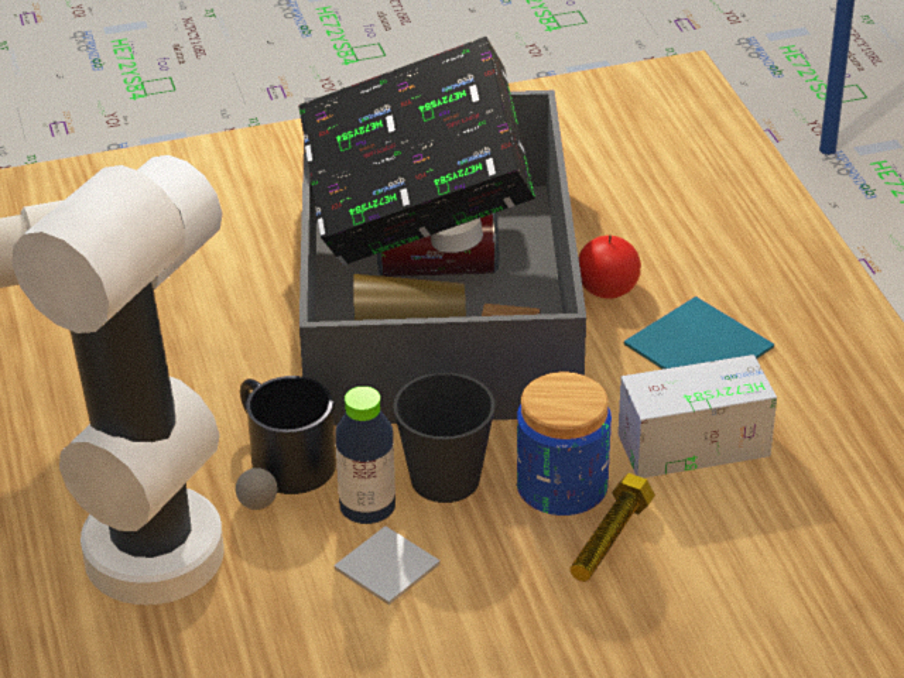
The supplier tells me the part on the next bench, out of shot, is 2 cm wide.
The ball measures 3 cm across.
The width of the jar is 8 cm.
